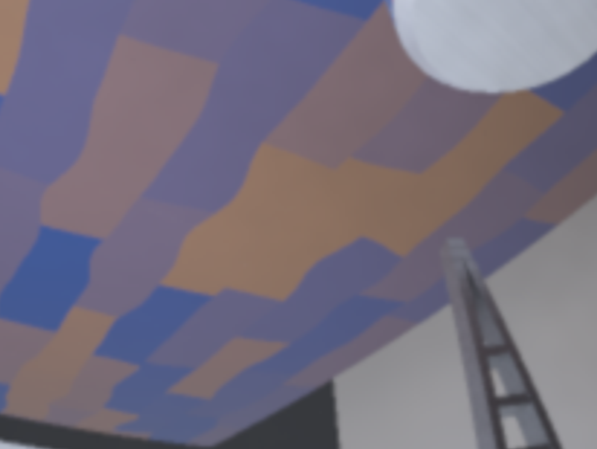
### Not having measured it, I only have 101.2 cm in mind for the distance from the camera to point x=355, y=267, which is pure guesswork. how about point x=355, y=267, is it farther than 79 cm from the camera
no

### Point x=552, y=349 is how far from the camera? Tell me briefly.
Maybe 70.8 cm.

